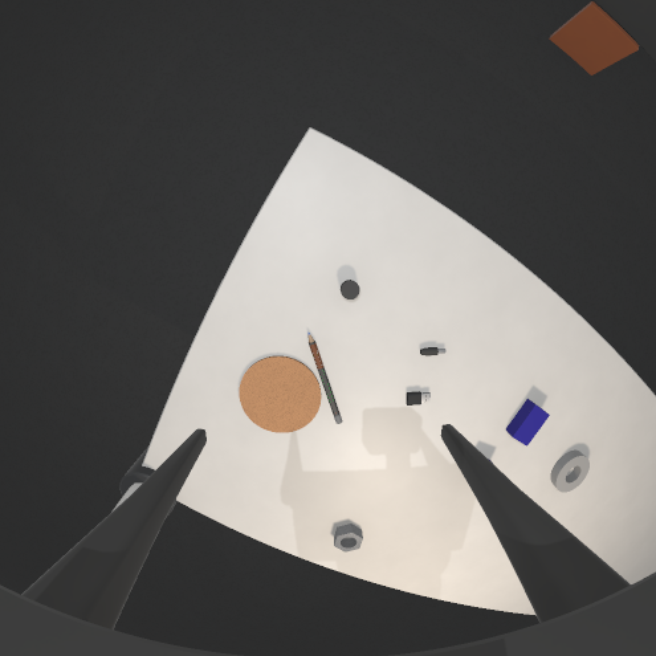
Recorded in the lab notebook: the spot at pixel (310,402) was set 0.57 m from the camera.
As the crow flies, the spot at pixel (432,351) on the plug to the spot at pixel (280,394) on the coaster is 0.25 m.
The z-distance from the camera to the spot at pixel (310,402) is 0.57 m.
